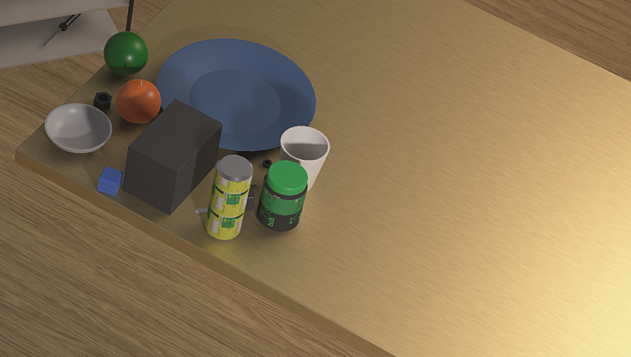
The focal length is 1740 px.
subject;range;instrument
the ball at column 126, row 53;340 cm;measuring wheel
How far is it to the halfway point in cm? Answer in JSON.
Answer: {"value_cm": 170}
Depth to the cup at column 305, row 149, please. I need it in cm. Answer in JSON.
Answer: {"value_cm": 334}
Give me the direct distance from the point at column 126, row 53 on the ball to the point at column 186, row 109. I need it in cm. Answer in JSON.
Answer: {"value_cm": 22}
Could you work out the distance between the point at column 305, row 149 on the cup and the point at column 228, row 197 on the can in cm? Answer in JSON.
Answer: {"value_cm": 27}
